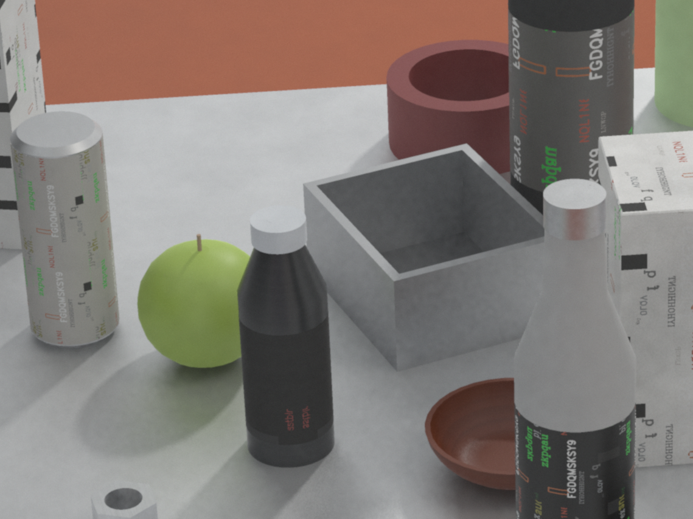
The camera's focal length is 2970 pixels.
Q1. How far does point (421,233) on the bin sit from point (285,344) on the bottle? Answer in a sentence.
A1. Point (285,344) on the bottle and point (421,233) on the bin are 26cm apart.

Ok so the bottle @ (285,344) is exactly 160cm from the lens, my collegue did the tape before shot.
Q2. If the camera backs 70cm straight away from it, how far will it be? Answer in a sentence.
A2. It works out to 230cm.

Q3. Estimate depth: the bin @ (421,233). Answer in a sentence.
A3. The range from the camera to the bin @ (421,233) is 184cm.

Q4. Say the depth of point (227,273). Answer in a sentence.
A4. Point (227,273) is at a depth of 170cm.

